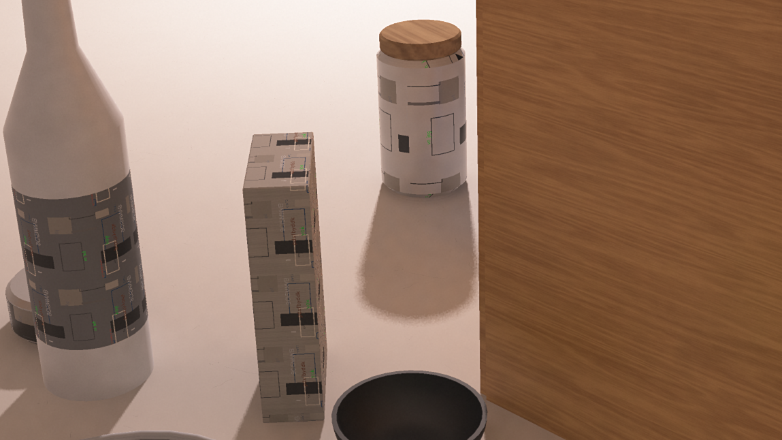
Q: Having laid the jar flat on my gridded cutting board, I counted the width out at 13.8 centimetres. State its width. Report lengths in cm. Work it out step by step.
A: True size = 13.8 cm (from the question)
So the width is 13.8 cm.
